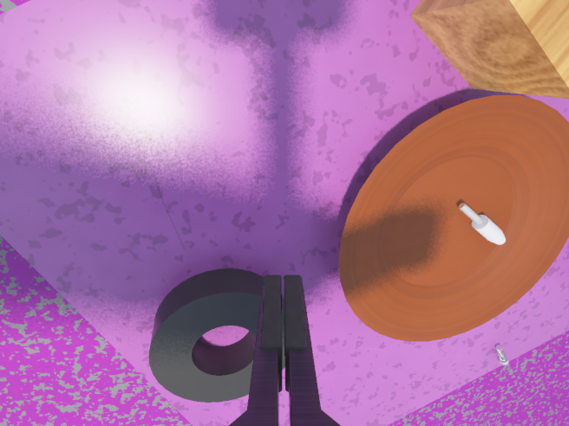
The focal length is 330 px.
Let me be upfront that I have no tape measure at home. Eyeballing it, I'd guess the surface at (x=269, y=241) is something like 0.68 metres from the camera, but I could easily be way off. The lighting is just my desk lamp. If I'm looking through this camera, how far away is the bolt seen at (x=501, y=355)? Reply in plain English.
The bolt seen at (x=501, y=355) sits about 0.245 metres away.

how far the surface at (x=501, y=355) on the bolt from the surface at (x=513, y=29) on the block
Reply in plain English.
My estimate is 0.23 metres.

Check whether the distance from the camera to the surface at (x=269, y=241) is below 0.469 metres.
yes

